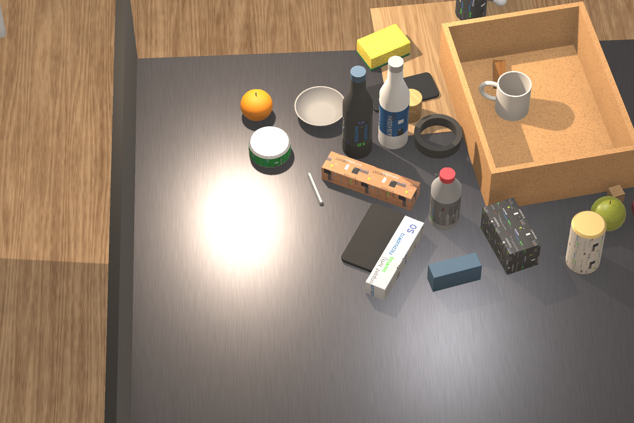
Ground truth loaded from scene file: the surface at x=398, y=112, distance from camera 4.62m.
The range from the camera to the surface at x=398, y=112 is 4.62m.
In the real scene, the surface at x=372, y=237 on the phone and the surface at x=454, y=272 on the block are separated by 0.24m, point to point.
